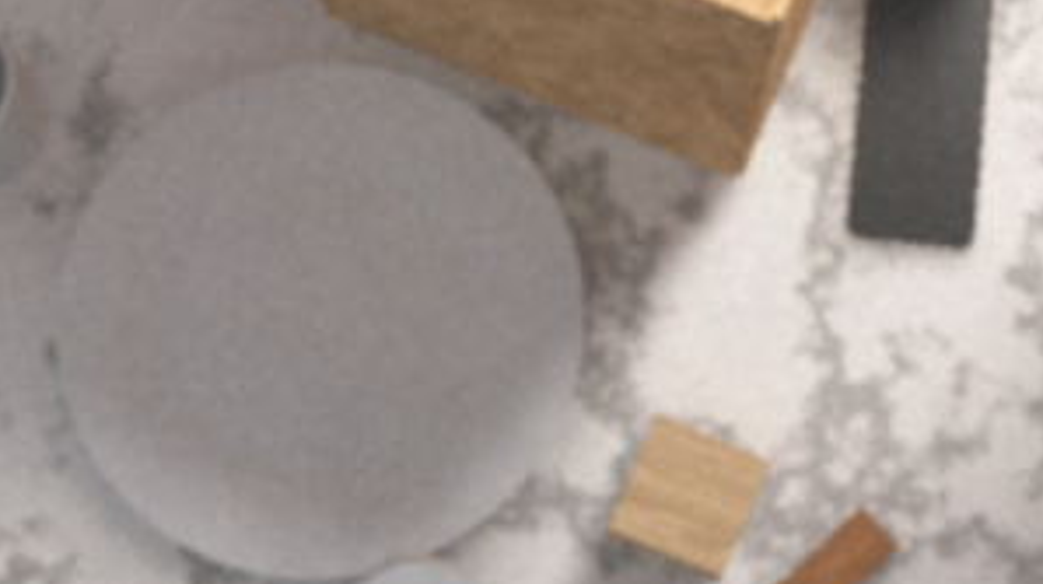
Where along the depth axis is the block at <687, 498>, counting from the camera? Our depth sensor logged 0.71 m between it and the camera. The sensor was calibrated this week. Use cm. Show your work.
Depth = 71.0 cm (given)
So the depth is 71.0 cm.
